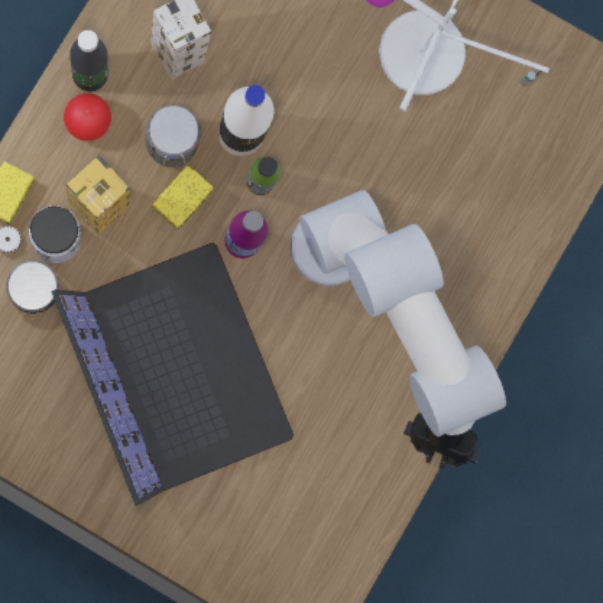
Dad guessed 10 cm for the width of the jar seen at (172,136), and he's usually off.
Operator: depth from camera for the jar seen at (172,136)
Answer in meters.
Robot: 2.73
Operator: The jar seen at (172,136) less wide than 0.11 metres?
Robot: Yes.
